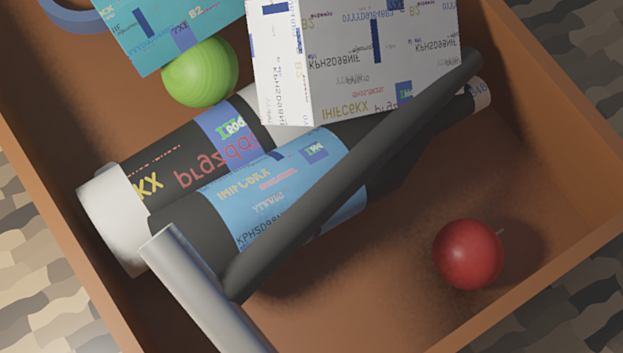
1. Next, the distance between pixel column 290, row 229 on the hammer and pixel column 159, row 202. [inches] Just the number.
6.1
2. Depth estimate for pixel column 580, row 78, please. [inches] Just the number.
29.9
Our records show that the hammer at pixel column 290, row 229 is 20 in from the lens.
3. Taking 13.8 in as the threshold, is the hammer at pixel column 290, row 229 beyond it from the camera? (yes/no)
Yes
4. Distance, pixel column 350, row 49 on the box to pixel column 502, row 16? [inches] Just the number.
6.1
